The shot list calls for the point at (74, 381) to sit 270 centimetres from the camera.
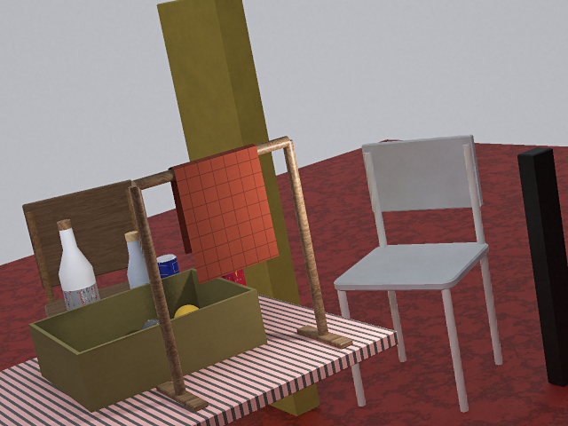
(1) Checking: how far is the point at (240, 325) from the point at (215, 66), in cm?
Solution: around 147 centimetres
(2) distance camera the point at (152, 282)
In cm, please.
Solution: around 190 centimetres
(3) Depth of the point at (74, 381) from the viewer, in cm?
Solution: around 202 centimetres
